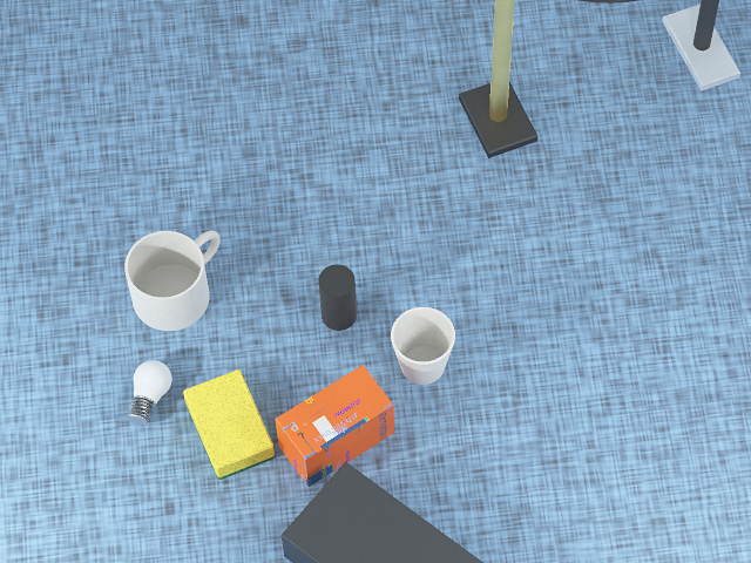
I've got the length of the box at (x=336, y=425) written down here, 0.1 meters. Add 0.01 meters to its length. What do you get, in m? Going by the figure you gave, it's 0.11 meters.
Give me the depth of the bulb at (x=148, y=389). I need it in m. The distance between the lens and the bulb at (x=148, y=389) is 1.91 meters.
